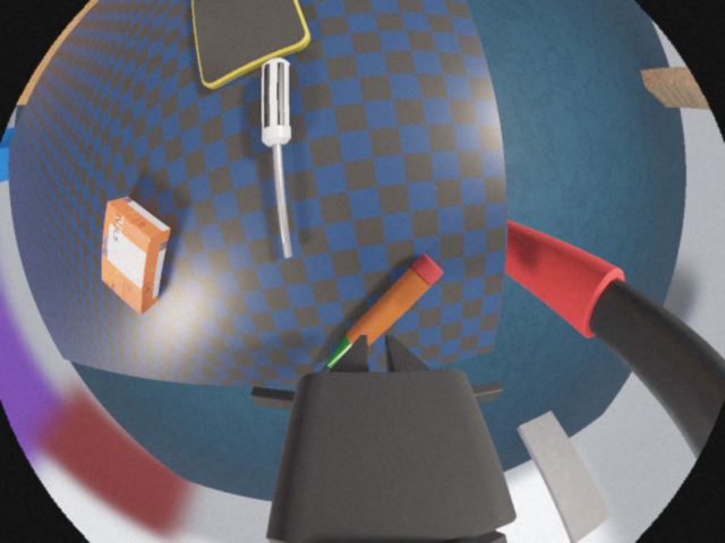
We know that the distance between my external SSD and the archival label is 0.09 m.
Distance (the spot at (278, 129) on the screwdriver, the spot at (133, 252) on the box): 0.14 m
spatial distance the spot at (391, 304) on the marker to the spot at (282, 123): 0.13 m
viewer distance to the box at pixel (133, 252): 0.12 m
